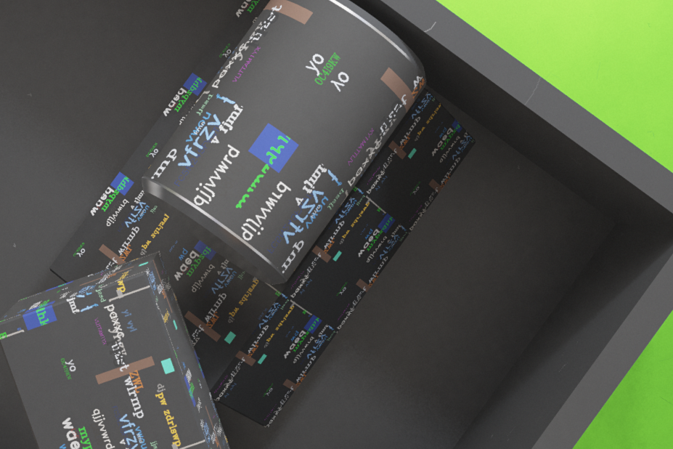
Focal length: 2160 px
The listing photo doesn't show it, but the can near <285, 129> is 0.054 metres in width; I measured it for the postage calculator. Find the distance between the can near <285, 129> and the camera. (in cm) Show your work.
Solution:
Actual size ~ 5.4 cm (given)
Opposite edges: (214, 77), (358, 180)
Size in the image = sqrt((358 - 214)**2 + (180 - 77)**2) = 177 px
Depth = focal length * actual size / size in the image = 2160 * 5.4 / 177 = 65.9 cm
